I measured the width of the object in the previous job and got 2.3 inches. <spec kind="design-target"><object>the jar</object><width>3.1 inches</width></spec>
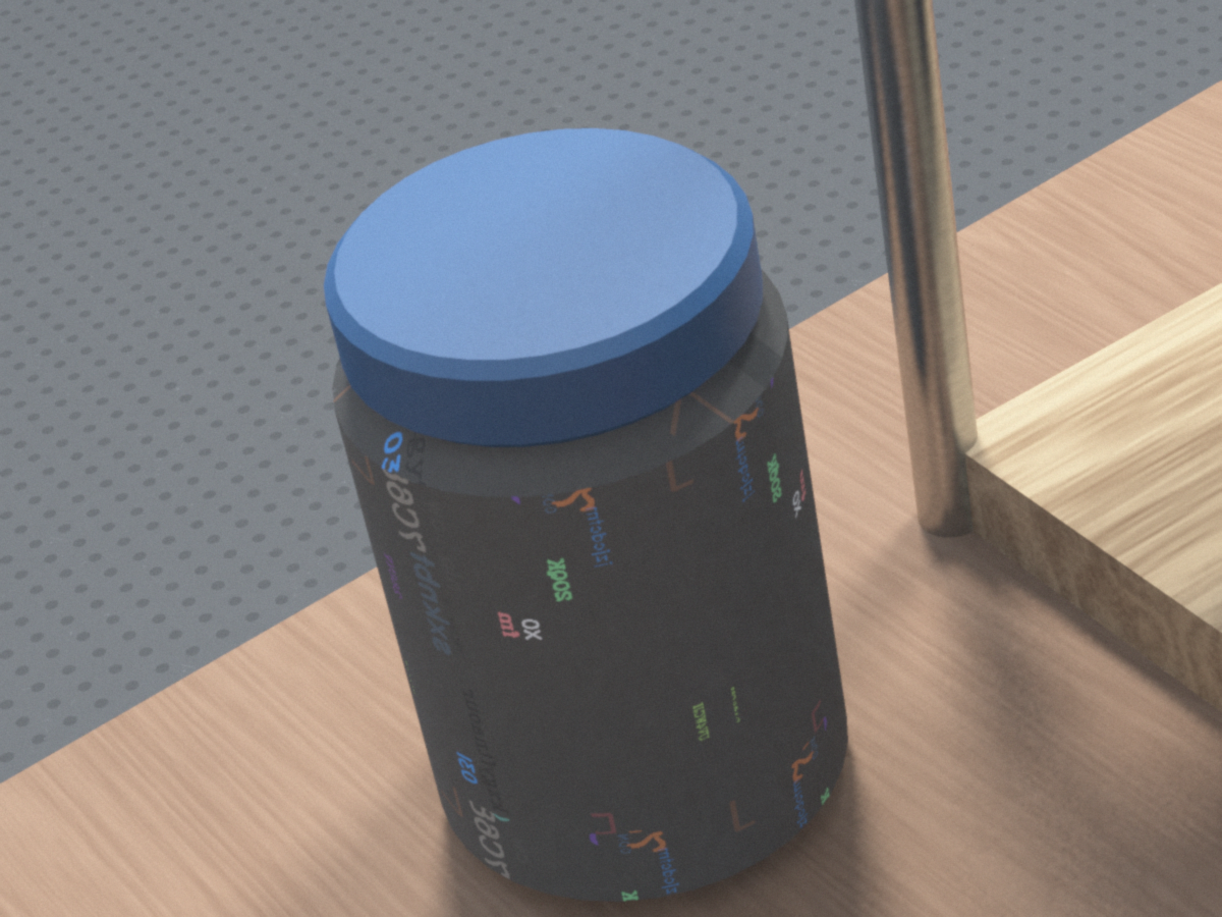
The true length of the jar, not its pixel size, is 4.6 inches.
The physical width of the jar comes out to 2.6 inches.
